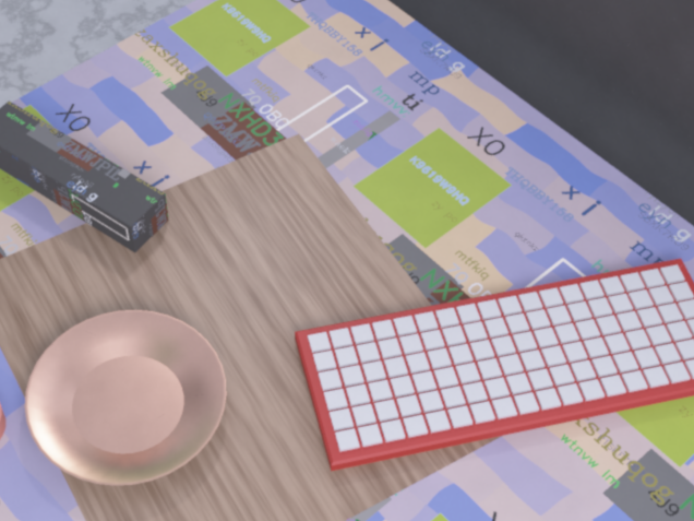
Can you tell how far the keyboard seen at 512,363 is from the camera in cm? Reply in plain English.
Roughly 98.3 centimeters.
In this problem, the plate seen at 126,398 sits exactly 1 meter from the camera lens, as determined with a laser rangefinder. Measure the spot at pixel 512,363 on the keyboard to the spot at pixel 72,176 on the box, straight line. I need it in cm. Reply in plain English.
44.6 centimeters
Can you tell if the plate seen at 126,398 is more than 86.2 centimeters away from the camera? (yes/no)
yes
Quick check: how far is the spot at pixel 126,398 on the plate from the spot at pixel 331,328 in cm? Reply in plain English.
It comes to 19.2 centimeters.
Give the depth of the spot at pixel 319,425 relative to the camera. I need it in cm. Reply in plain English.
It's 99.1 centimeters away.
